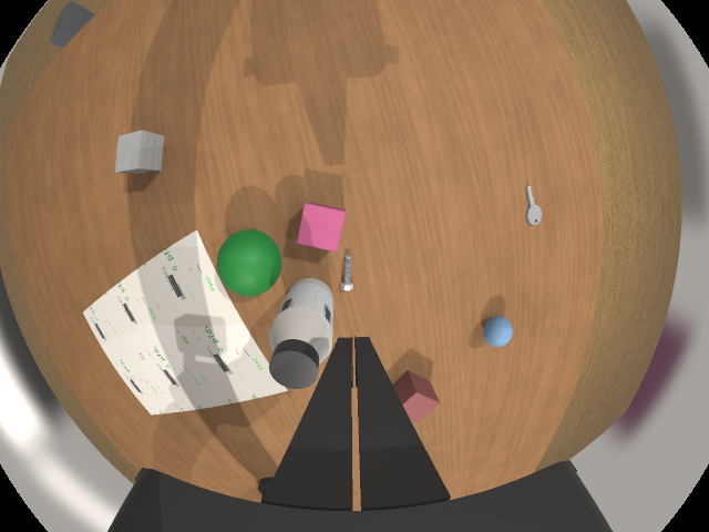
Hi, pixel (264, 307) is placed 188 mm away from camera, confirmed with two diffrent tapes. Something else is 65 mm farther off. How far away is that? 253 mm
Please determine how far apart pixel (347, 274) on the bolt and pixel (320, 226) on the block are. 45 mm
